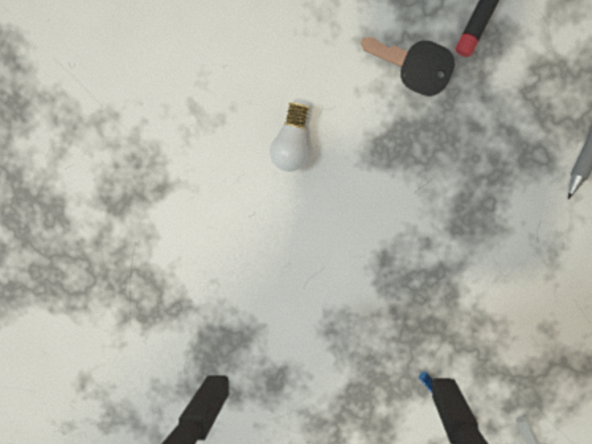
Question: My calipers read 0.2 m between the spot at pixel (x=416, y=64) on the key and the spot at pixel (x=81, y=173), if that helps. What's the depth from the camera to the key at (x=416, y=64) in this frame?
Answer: The camera is 0.232 m from the key at (x=416, y=64).

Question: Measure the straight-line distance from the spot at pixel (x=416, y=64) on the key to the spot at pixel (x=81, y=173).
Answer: You said it's 0.2 m.

